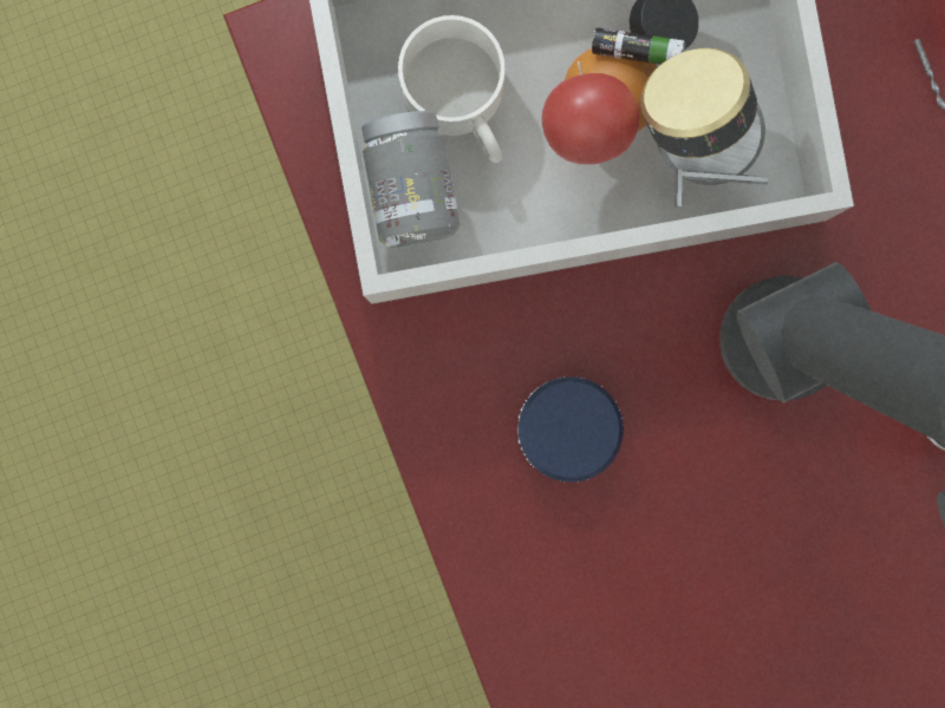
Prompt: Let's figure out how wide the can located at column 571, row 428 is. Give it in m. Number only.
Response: 0.08

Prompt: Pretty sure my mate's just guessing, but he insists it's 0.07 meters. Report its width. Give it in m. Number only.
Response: 0.08

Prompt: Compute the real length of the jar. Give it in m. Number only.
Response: 0.1

